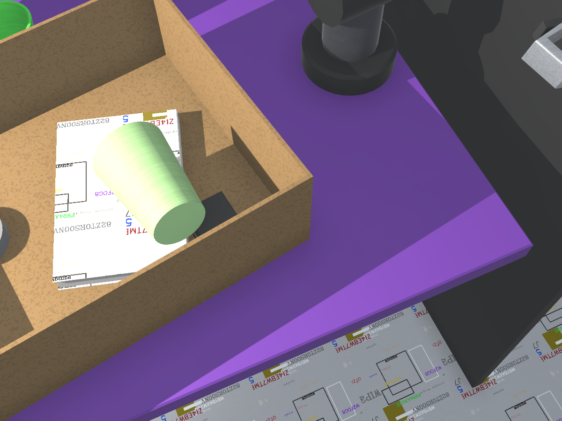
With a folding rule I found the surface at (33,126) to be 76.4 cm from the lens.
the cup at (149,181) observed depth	61.5 cm
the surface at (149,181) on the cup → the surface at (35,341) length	16.8 cm
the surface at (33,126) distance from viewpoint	76.4 cm
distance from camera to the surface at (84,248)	66.7 cm
